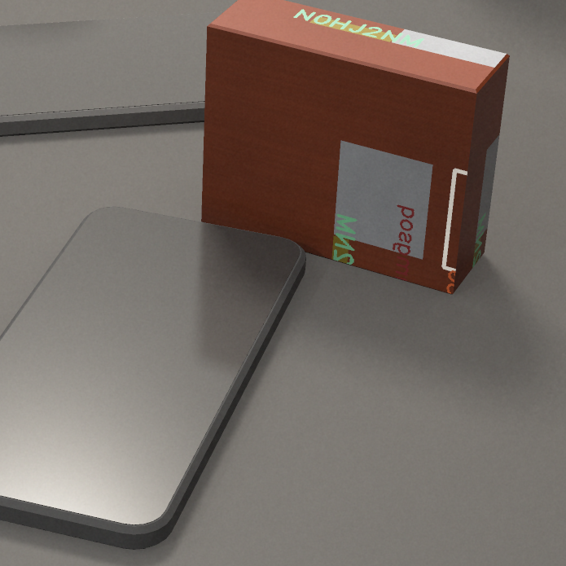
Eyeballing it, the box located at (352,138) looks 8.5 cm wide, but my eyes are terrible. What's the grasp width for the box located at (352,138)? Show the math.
Depth ≈ 62.9 cm
Edges: (204, 108), (494, 177)
Size in the image = √((494 - 204)² + (177 - 108)²) = 298 px
Focal length ≈ 1990 px
Physical size = depth · size in the image / focal length = 62.9 · 298 / 1990 = 9.4 cm
